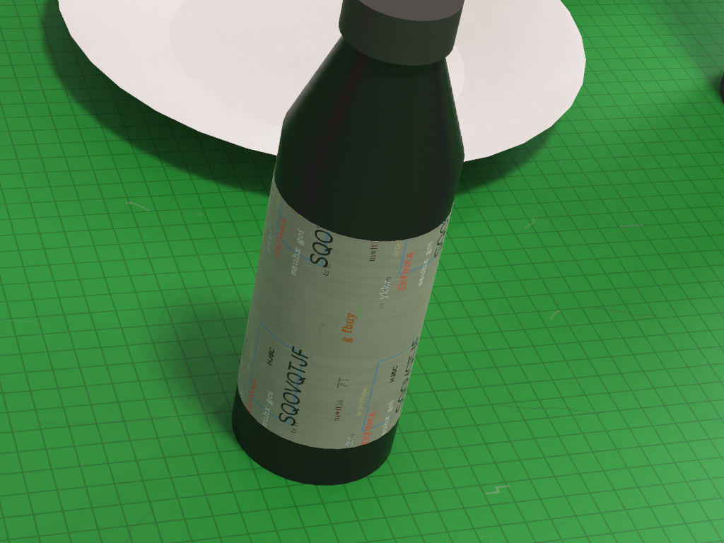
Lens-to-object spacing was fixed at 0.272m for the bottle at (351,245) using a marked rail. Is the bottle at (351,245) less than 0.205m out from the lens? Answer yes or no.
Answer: no
